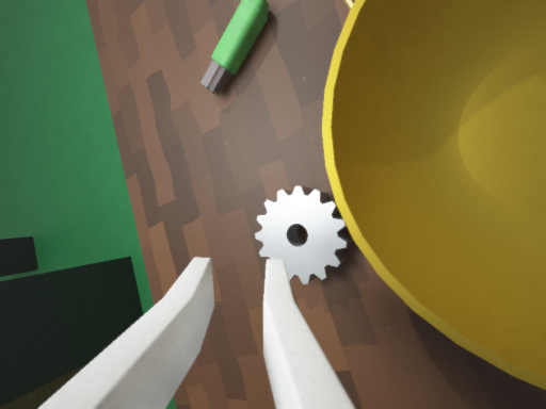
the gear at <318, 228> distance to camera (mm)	118
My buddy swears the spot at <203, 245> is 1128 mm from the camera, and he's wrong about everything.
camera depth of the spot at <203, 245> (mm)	167
